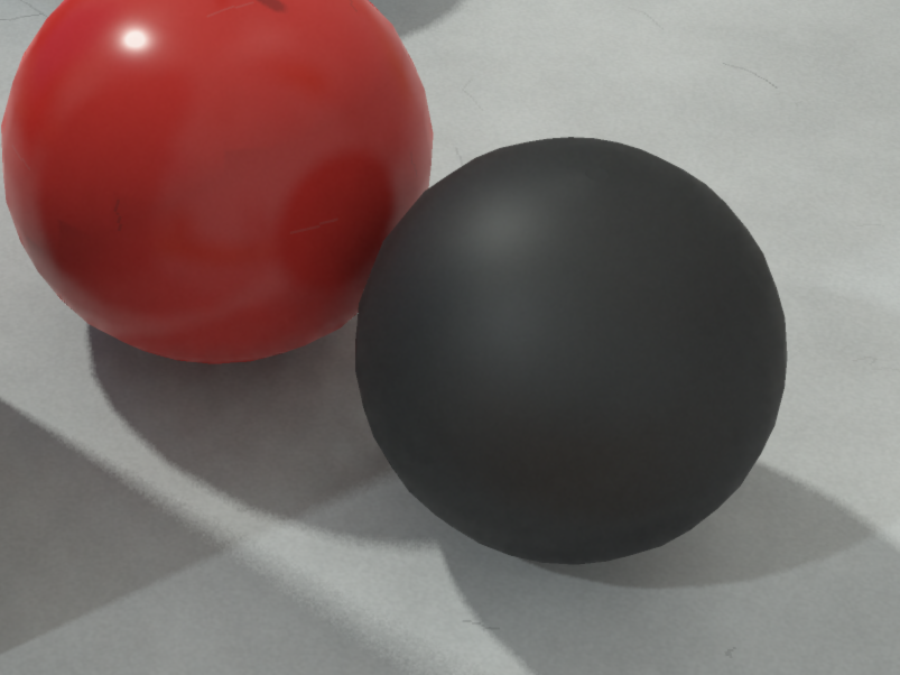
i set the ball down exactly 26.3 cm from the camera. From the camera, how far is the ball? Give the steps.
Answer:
Distance = 26.3 cm (as stated)
Answer: 26.3 cm
